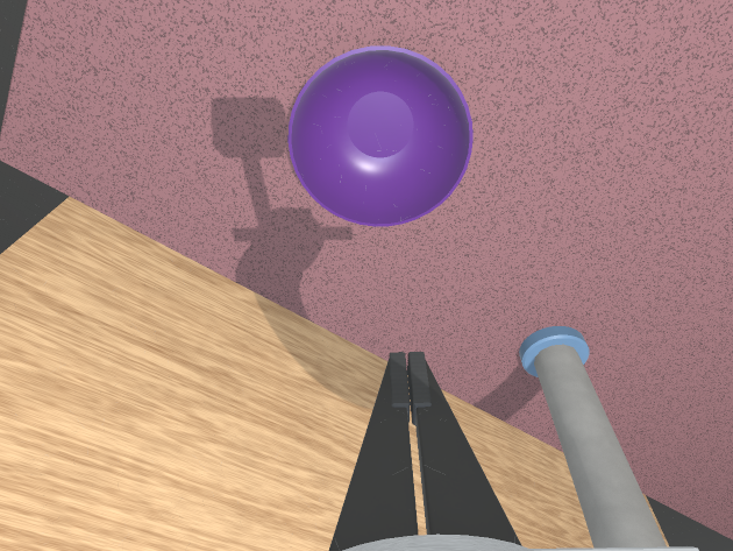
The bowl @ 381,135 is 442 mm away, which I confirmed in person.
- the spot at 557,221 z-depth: 501 mm
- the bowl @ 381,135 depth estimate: 442 mm
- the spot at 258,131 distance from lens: 447 mm
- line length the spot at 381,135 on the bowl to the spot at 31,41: 330 mm
